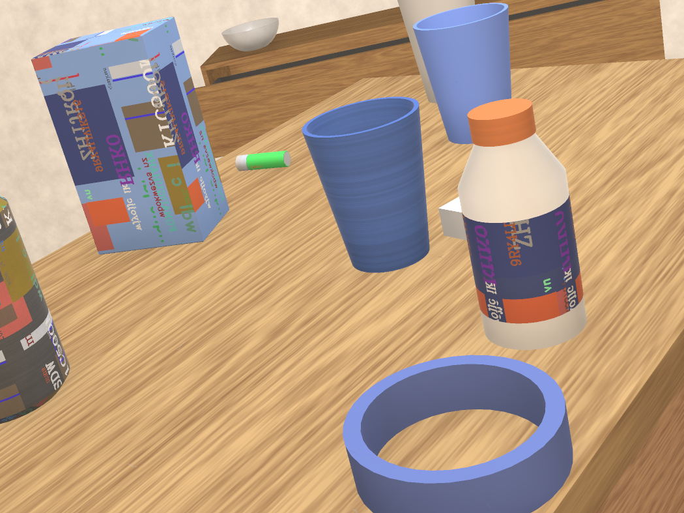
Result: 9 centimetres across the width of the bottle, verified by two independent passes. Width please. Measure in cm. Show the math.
Real size = 9.0 cm (given)
There's nothing to calculate: the width is 9.0 cm.
